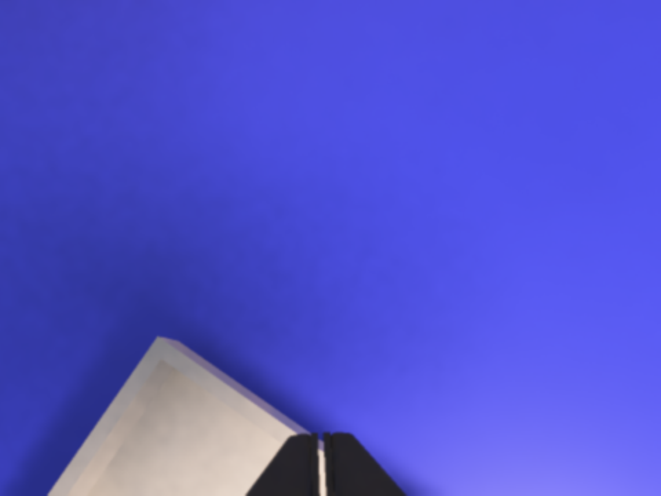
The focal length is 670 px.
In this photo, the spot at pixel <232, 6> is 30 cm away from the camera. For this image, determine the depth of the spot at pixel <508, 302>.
About 26.8 cm.
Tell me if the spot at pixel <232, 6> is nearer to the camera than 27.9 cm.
No.
